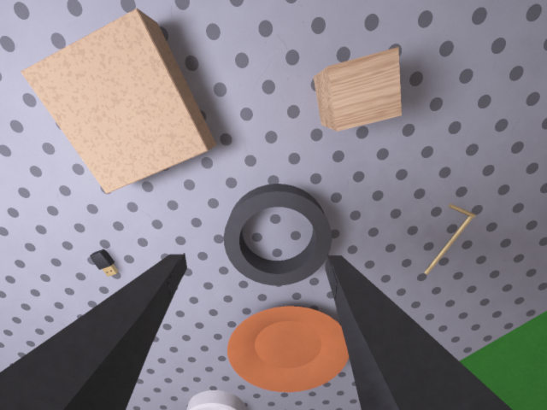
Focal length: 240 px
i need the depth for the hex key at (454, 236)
263 millimetres.

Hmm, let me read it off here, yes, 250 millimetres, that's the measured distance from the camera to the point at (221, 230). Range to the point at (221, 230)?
250 millimetres.

